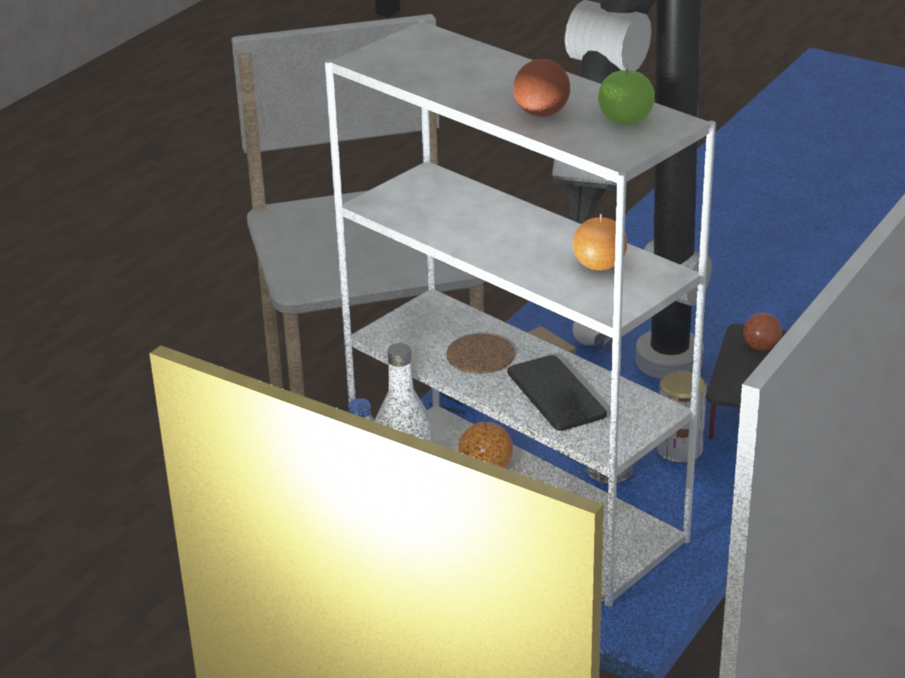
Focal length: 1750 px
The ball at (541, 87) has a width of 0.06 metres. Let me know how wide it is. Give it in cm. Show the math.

Physical span ≈ 6.0 cm, as given
There's nothing to calculate: the width is 6.0 cm.
